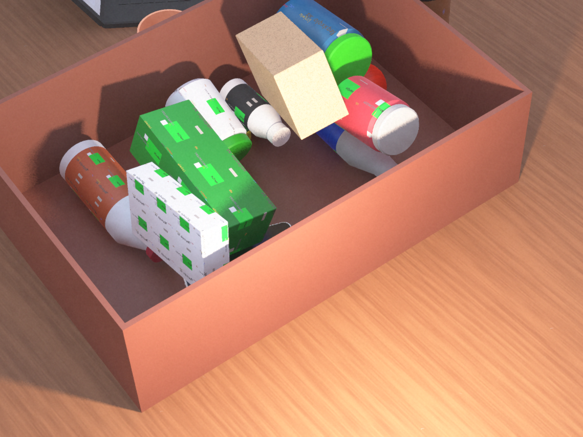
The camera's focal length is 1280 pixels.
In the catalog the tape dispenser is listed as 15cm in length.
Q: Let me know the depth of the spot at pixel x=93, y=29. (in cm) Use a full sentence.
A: The distance between the lens and the spot at pixel x=93, y=29 is 196cm.
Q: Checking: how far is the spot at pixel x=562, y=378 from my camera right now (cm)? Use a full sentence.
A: Measured from the camera, the spot at pixel x=562, y=378 is 154cm away.
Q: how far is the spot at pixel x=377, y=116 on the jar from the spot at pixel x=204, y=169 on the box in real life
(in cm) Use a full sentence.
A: Between the spot at pixel x=204, y=169 on the box and the spot at pixel x=377, y=116 on the jar, the distance is 23cm.
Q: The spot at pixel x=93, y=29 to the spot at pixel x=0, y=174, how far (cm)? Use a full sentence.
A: The vector from the spot at pixel x=93, y=29 to the spot at pixel x=0, y=174 has a length of 48cm.
